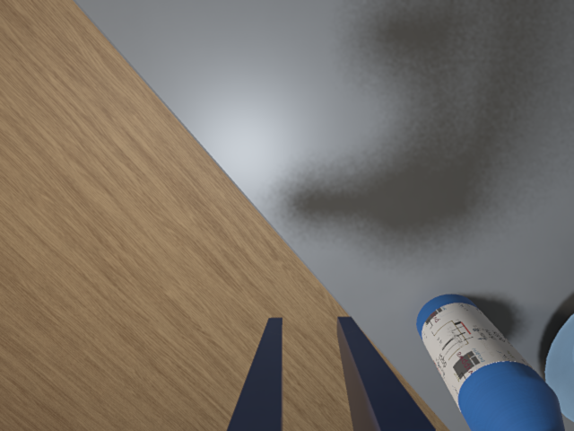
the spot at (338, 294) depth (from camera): 302 mm.
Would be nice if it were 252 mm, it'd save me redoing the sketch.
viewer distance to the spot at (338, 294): 302 mm.
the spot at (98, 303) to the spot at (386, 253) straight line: 1410 mm.
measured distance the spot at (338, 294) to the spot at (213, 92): 193 mm.
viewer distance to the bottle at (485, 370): 216 mm.
